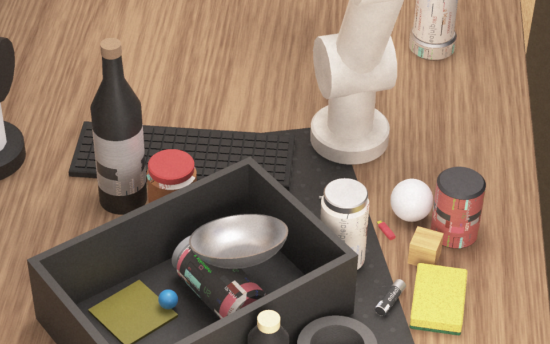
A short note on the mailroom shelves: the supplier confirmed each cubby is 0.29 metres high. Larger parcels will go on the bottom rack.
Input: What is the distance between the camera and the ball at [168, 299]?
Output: 1.89 metres
